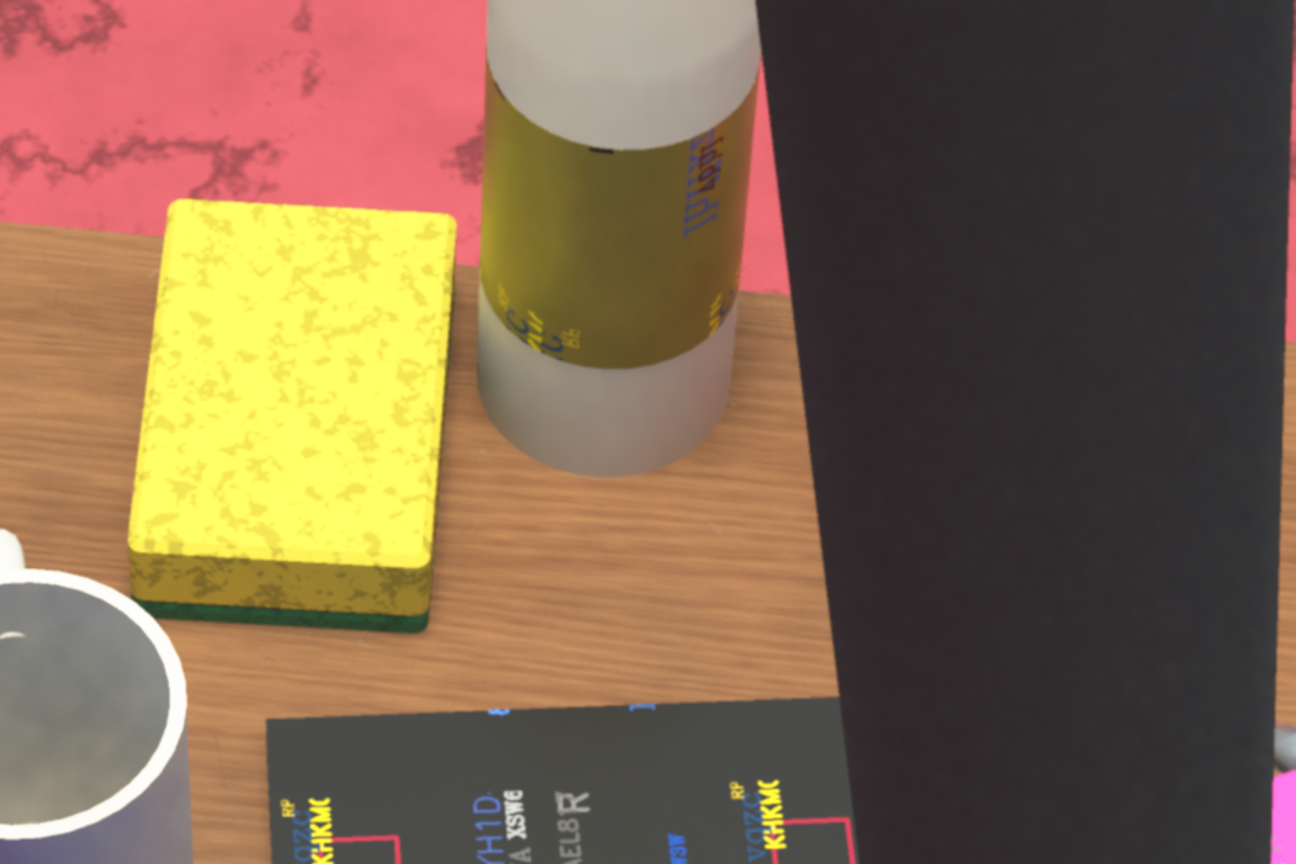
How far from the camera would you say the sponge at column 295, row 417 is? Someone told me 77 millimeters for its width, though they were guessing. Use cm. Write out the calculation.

True size ~ 6.9 cm
Edges: (144, 404), (444, 427)
Size in the image = sqrt((444 - 144)**2 + (427 - 404)**2) = 301 px
Focal length ~ 5150 px
Depth = focal length * true size / size in the image = 5150 * 6.9 / 301 = 118.1 cm
